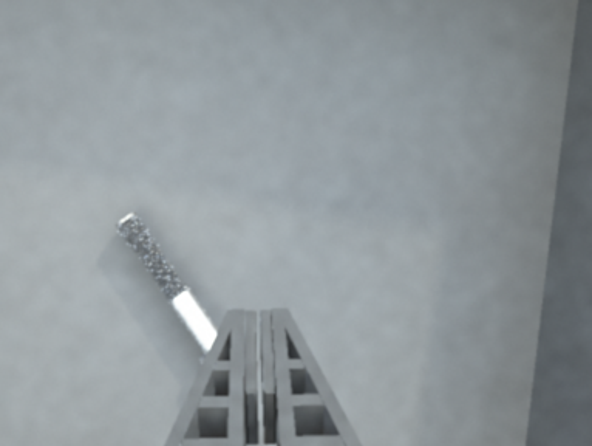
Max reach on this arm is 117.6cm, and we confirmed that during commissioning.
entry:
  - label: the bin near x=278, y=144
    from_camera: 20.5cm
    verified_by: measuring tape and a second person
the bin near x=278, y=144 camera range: 20.5cm.
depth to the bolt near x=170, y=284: 18.9cm.
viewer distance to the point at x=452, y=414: 21.2cm.
